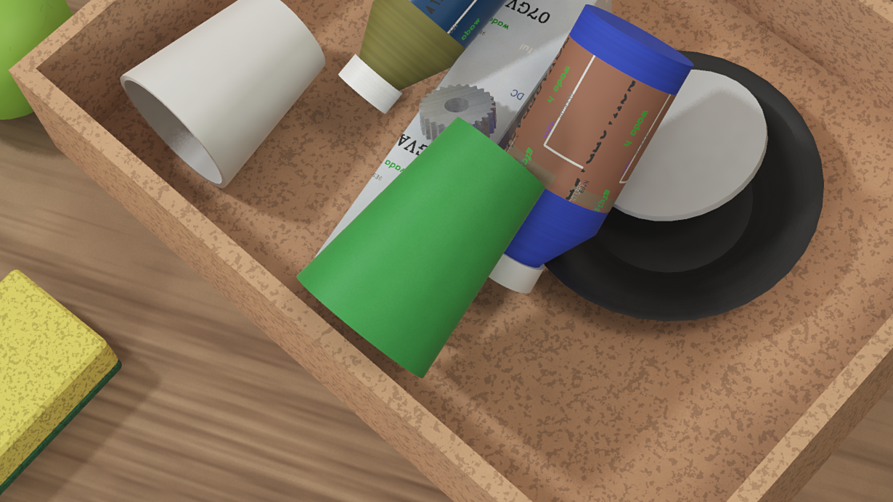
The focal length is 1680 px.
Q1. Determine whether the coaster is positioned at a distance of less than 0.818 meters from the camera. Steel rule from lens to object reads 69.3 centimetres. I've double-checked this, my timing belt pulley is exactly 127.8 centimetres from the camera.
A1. yes

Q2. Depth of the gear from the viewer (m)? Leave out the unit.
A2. 0.689

